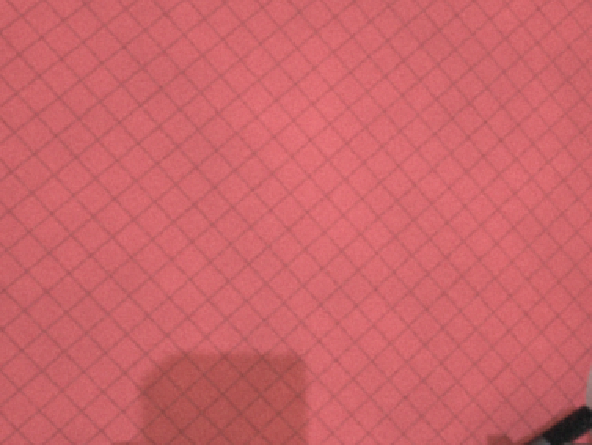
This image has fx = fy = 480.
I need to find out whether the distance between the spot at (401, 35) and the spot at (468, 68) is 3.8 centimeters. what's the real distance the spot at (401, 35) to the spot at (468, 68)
2.5 centimeters
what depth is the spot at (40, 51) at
16.1 centimeters
